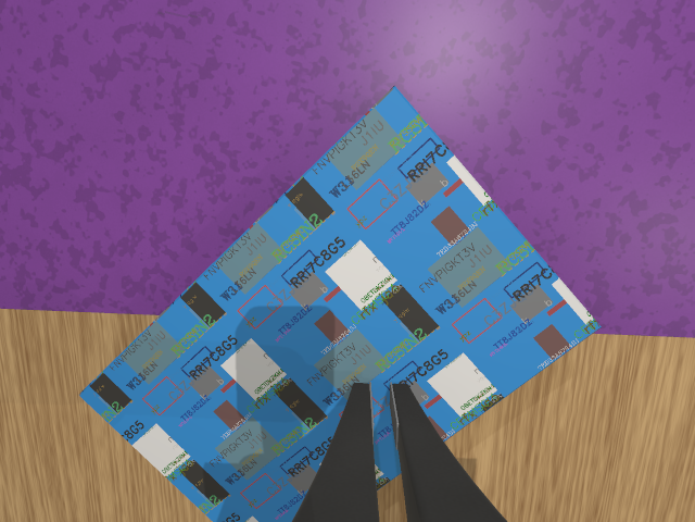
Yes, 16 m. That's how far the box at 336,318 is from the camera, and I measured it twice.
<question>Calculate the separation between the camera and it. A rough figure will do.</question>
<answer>That 16 m doesn't fit this picture. I'd estimate 0.14 m.</answer>
